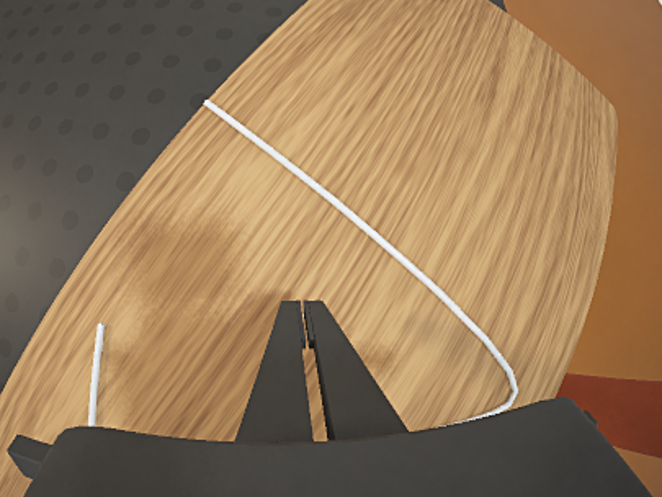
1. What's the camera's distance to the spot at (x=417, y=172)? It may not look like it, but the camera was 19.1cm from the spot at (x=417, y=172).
The z-distance from the camera to the spot at (x=417, y=172) is 19.1cm.
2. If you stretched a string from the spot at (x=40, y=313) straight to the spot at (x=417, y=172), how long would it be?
Measured point to point, the spot at (x=40, y=313) and the spot at (x=417, y=172) are 22.5cm apart.
